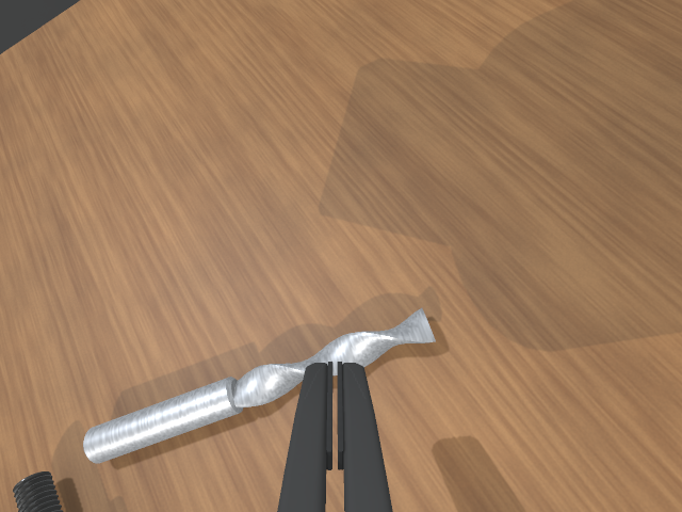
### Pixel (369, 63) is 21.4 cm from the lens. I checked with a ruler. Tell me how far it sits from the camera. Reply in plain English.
It's 21.4 cm away.

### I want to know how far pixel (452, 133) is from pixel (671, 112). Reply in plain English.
It comes to 8 cm.

